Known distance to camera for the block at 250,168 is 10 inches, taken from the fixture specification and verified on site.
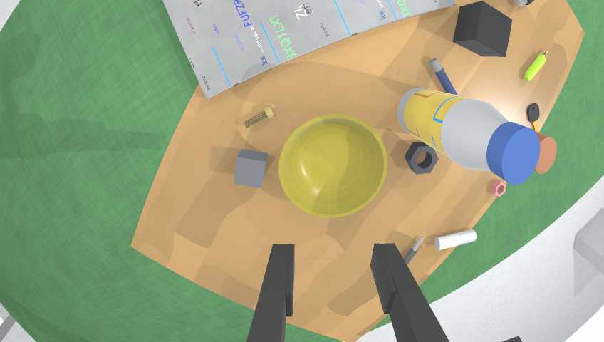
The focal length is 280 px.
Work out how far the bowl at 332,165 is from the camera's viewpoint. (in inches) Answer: Approximately 11 inches
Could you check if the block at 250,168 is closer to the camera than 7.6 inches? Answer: No
